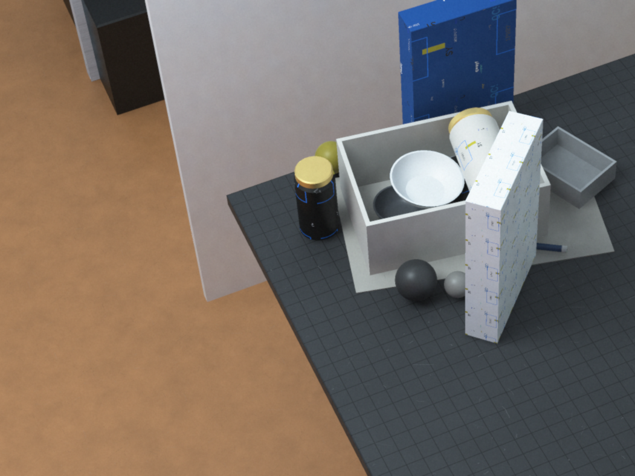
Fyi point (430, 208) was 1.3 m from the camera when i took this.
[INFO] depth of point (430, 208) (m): 1.3
